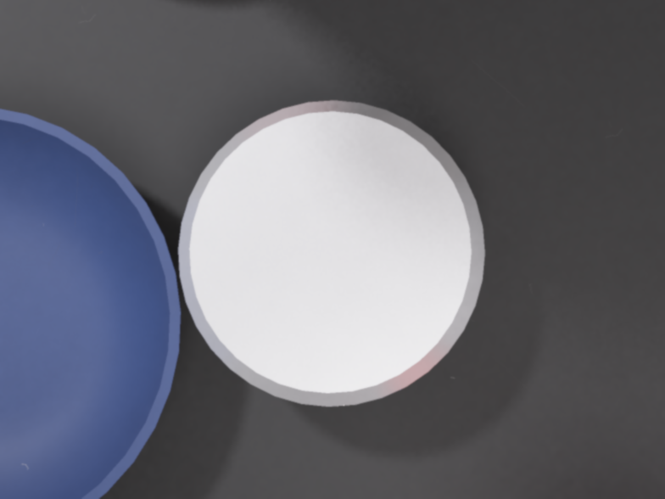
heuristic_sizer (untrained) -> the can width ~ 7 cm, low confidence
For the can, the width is 8 cm.
